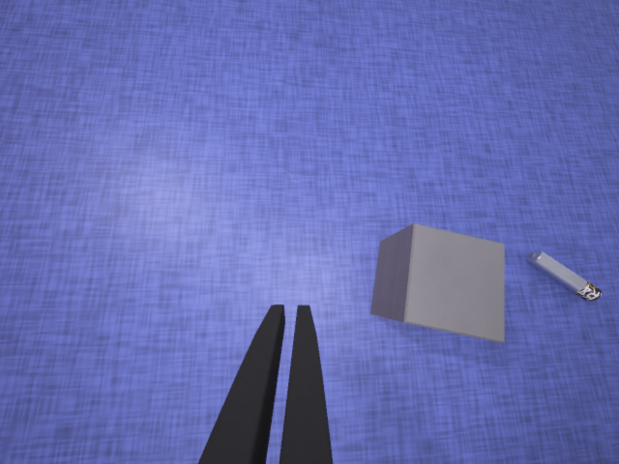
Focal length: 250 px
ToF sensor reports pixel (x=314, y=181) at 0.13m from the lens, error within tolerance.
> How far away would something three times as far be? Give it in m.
0.39m
